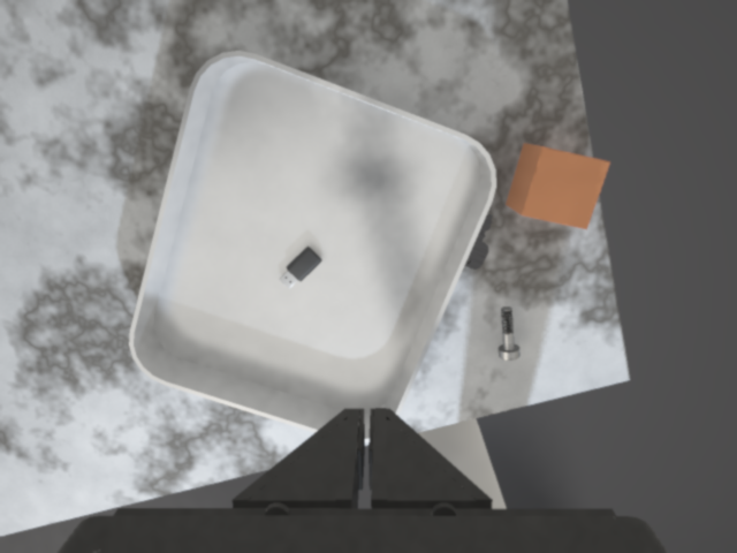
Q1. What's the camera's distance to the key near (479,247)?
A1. roughly 17.5 inches

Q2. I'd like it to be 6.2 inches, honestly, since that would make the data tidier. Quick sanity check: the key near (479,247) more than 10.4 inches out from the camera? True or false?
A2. true

